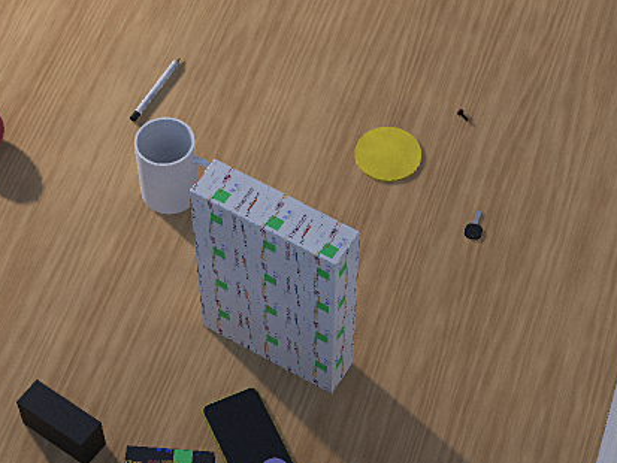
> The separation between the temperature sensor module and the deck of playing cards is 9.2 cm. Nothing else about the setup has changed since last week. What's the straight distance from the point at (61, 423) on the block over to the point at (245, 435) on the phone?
Straight line: 22 cm.
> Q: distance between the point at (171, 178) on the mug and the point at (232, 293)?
Just about 22 cm.
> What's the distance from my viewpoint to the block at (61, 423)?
I'd estimate 190 cm.
